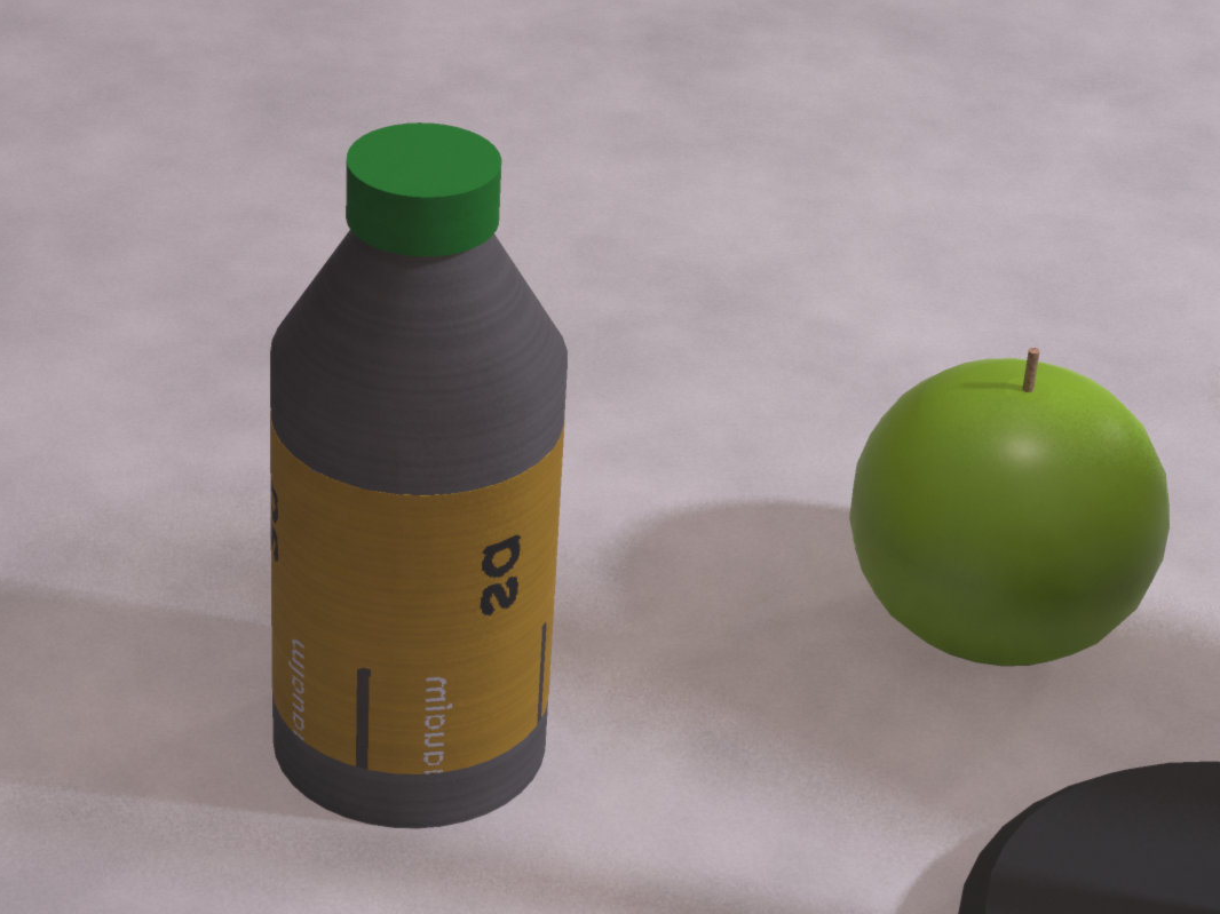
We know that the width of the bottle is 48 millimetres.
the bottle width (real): 48 millimetres
